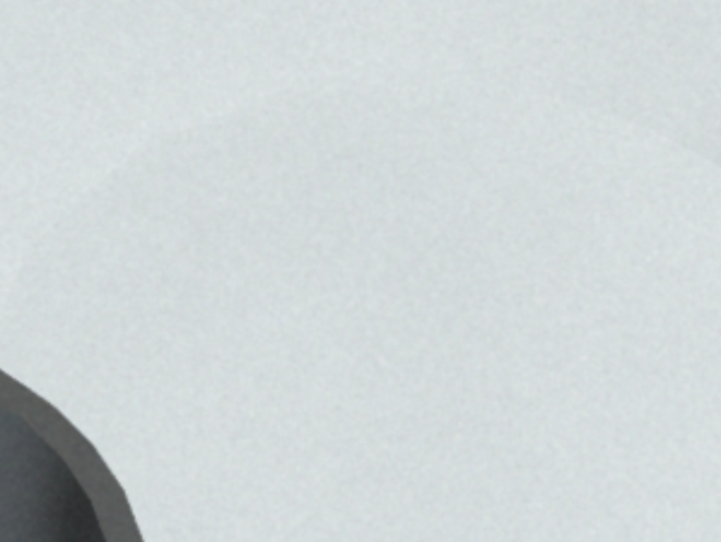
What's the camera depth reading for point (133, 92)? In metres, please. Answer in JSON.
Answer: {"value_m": 0.605}
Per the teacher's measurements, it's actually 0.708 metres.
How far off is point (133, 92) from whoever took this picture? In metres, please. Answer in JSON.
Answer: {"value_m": 0.708}
